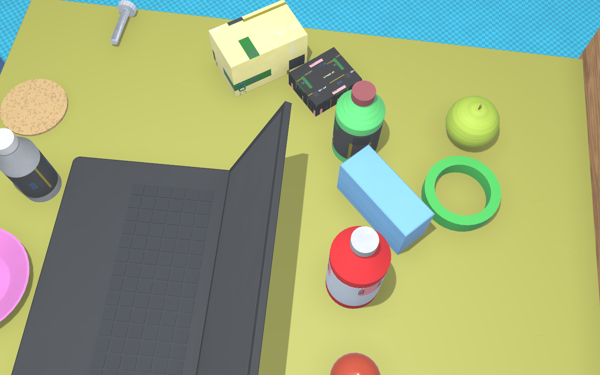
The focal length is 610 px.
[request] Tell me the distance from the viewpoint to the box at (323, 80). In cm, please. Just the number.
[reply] 88.6
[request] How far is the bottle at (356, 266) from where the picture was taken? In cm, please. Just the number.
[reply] 66.1
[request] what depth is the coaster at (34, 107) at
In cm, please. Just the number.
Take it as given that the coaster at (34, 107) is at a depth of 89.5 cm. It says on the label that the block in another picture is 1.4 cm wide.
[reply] 89.5
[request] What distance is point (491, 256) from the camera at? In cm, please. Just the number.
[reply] 80.6
